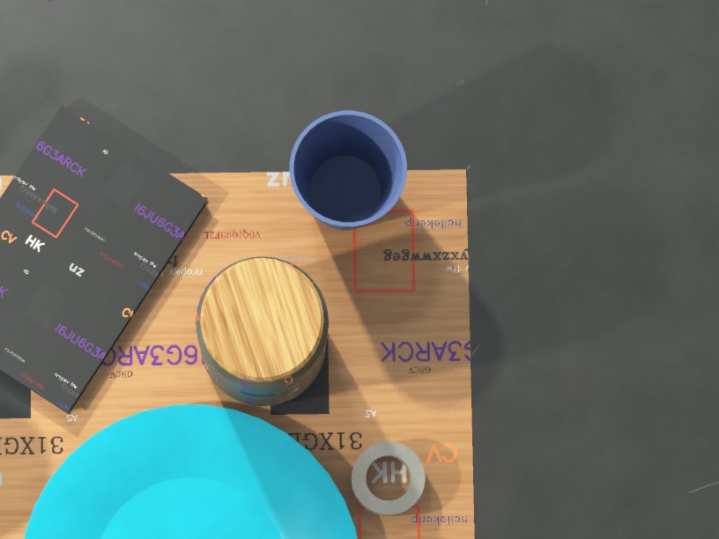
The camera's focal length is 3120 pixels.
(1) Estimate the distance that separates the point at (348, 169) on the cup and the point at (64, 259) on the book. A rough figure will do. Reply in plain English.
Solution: Straight-line distance, the point at (348, 169) on the cup to the point at (64, 259) on the book: 0.2 m.
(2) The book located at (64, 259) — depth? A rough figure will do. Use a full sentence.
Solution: The distance between the lens and the book located at (64, 259) is 2.2 m.
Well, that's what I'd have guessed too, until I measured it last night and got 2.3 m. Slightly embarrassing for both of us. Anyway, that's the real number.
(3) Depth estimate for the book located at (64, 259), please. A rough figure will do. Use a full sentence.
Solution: The book located at (64, 259) sits 2.3 m from the camera.
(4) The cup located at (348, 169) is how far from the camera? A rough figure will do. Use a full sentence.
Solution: In camera coordinates, the cup located at (348, 169) has a depth of 2.3 m.
